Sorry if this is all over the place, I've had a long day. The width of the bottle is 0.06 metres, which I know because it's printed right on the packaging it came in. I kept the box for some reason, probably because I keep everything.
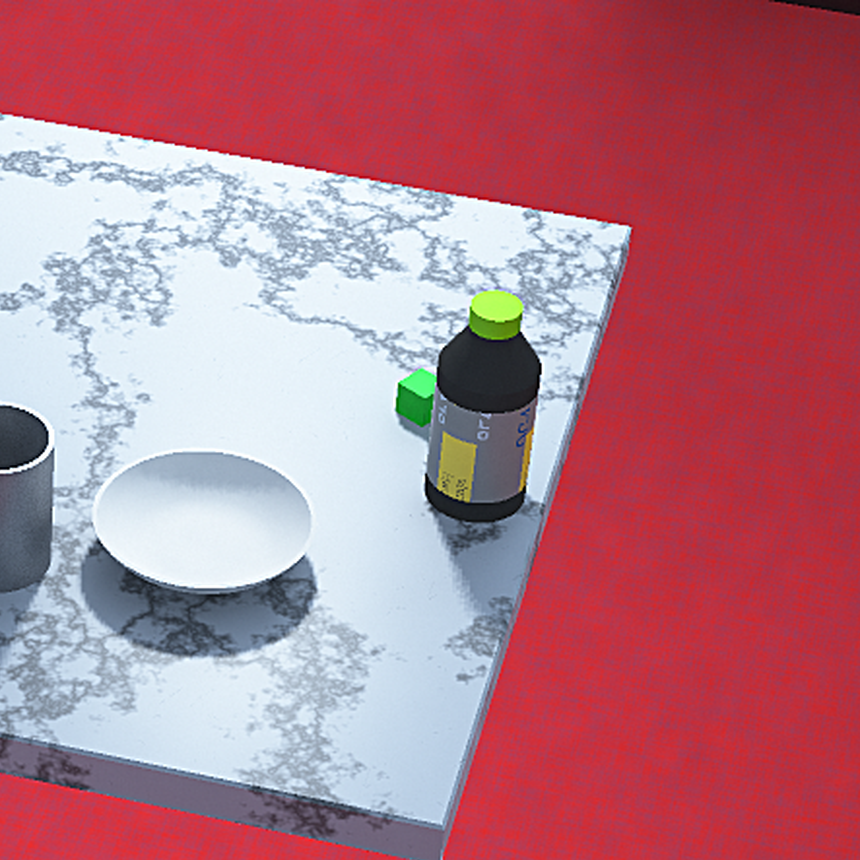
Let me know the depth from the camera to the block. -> 2.36 metres
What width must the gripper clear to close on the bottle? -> 0.06 metres
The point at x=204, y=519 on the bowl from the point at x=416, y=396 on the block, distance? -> 0.17 metres
